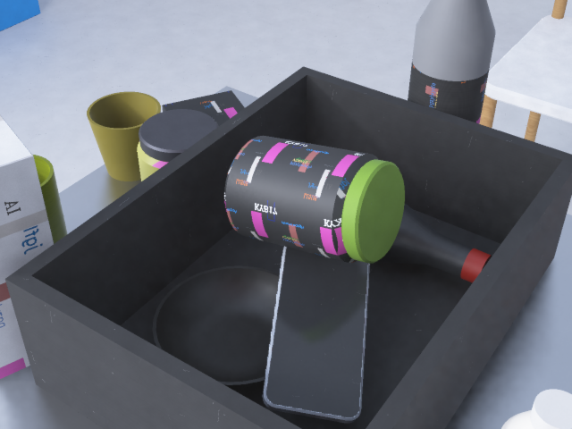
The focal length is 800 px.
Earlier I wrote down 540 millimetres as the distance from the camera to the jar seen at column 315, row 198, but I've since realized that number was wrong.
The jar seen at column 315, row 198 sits 621 millimetres from the camera.
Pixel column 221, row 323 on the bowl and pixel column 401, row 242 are 182 millimetres apart.
